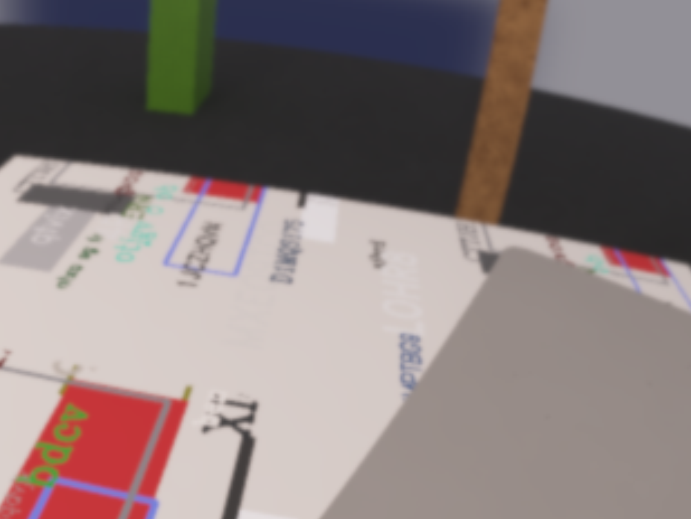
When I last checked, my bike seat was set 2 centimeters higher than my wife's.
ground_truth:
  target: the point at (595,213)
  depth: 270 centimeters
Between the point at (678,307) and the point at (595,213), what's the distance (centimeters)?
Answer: 248.2 cm.
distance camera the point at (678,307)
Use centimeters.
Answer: 36 cm.
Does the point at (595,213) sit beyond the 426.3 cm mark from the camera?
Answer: No.
